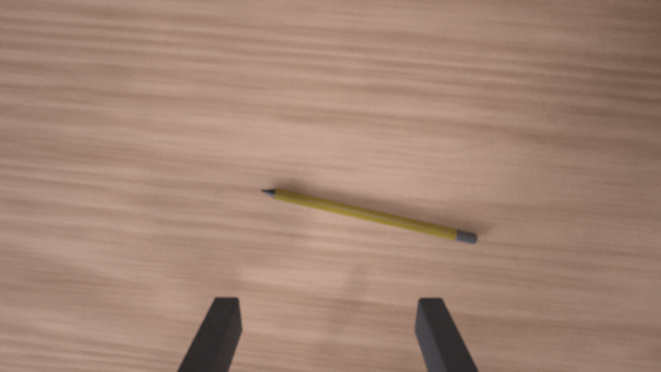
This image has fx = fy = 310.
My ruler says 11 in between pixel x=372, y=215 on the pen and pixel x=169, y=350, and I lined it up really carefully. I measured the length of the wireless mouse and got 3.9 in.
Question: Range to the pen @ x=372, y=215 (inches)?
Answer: 10.3 in

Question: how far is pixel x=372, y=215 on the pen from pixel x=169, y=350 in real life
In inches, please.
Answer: 11 in

